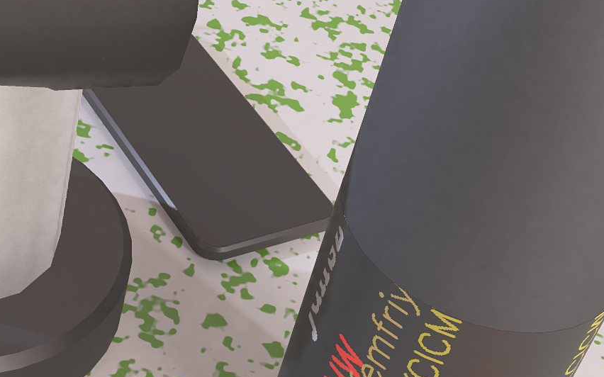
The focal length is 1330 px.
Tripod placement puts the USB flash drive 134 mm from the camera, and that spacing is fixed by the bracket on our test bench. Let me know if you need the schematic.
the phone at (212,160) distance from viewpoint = 622 mm.
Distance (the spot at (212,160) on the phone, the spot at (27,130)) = 186 mm.
